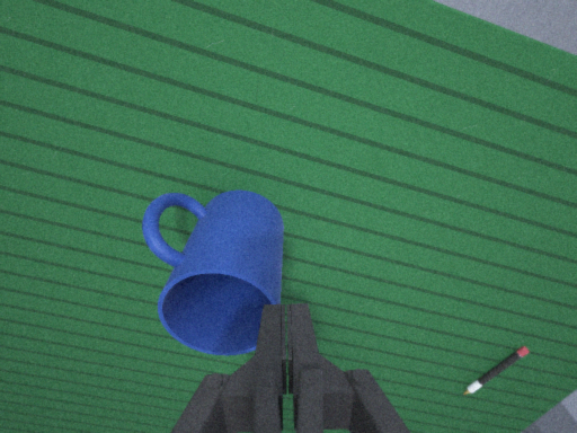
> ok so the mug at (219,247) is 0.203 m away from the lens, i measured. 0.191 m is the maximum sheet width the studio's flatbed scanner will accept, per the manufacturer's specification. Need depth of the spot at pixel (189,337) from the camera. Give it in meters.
0.222 m.
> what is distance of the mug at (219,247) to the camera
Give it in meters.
0.203 m.
